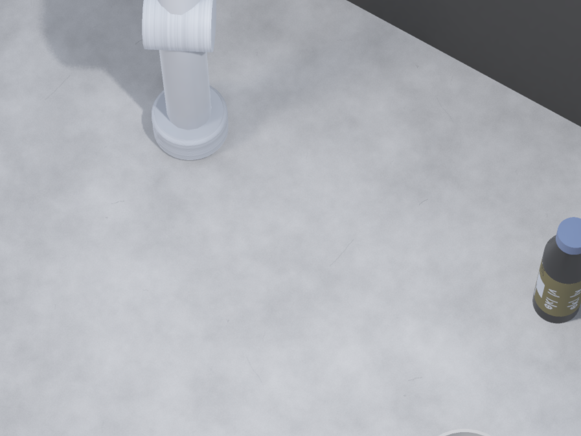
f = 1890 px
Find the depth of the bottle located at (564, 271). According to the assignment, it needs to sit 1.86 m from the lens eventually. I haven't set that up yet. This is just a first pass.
1.65 m.

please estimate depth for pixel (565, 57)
1.76 m.

